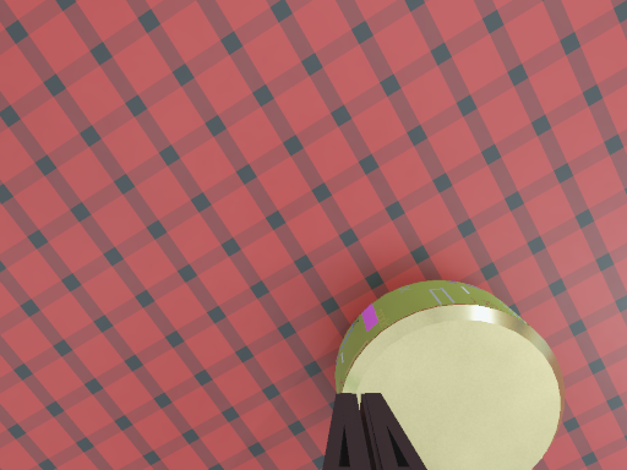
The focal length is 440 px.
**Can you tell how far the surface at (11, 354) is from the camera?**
Maybe 19.1 centimetres.

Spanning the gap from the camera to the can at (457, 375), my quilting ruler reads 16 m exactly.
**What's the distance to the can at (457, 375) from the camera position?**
16 m can't be right. It looks like about 15.8 centimetres.

